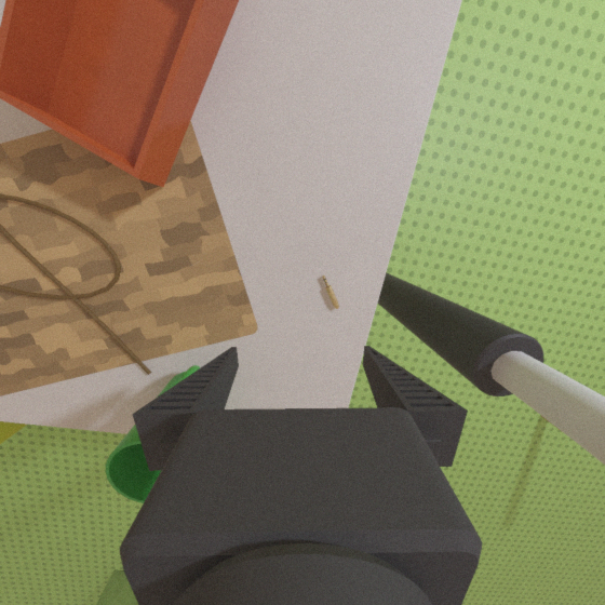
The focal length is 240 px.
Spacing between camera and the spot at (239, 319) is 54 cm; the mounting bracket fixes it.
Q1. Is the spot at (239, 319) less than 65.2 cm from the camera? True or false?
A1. True.

